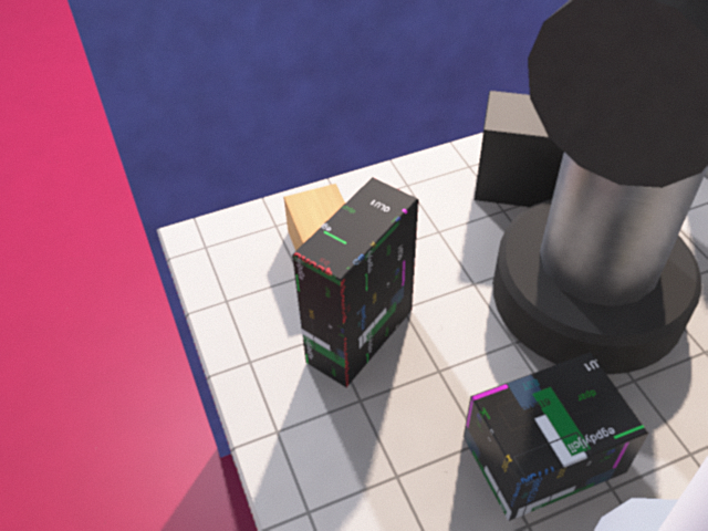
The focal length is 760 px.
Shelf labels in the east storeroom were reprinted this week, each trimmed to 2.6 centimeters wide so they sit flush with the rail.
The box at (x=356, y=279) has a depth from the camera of 36.5 centimeters.
